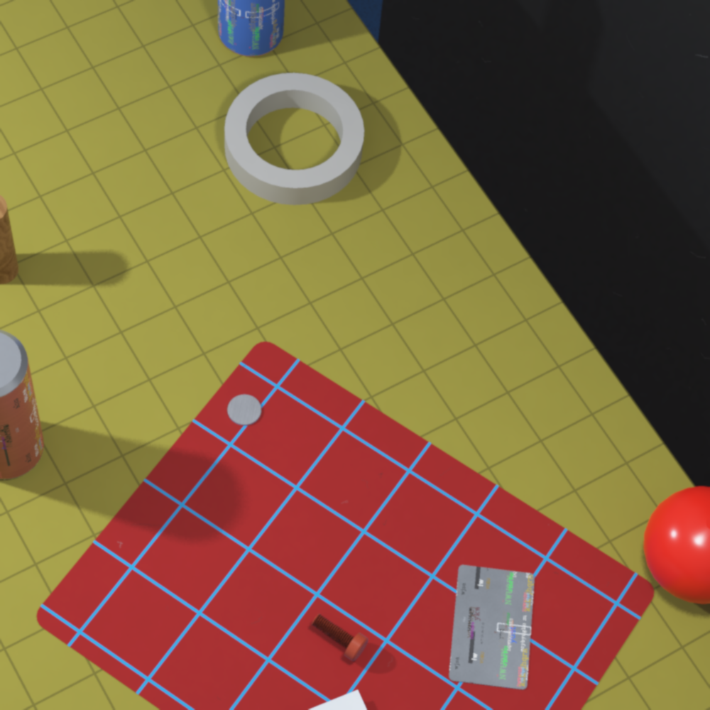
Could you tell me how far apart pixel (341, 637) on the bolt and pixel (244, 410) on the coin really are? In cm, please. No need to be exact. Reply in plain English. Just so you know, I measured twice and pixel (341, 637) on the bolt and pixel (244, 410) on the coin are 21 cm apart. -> 21 cm
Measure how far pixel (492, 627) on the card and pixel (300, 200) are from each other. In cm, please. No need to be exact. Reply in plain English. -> Straight line: 41 cm.
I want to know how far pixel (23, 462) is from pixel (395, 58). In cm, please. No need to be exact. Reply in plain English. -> It comes to 103 cm.
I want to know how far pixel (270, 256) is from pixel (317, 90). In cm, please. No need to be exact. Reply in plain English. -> It comes to 16 cm.
